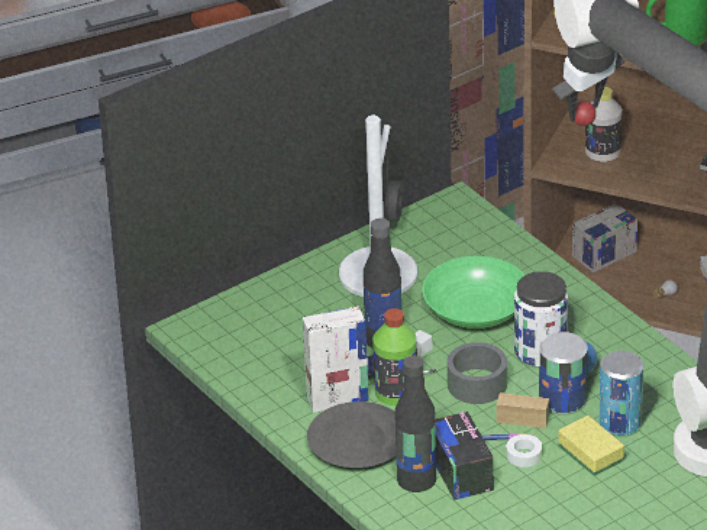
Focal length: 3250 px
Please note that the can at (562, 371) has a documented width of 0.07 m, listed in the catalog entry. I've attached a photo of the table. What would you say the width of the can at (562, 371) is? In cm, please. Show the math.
Physical size = 7.0 cm (as stated)
There's nothing to calculate: the width is 7.0 cm.
